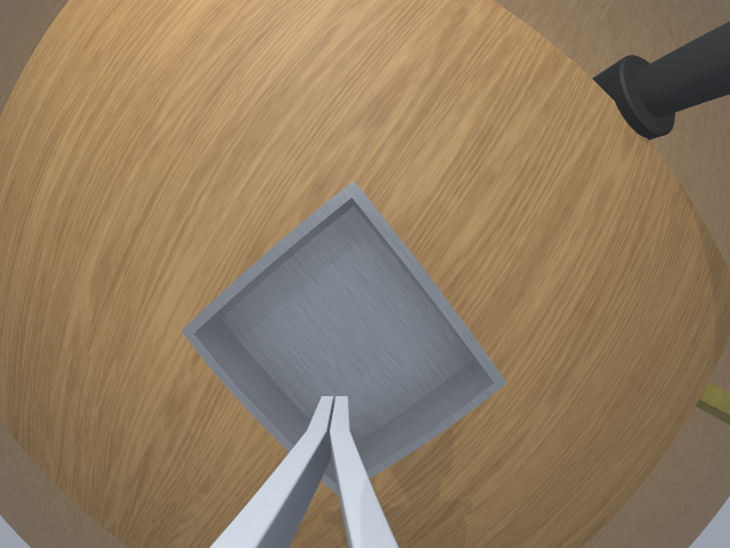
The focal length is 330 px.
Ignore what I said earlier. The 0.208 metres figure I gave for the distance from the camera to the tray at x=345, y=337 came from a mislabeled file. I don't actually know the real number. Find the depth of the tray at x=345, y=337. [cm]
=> 24.3 centimeters
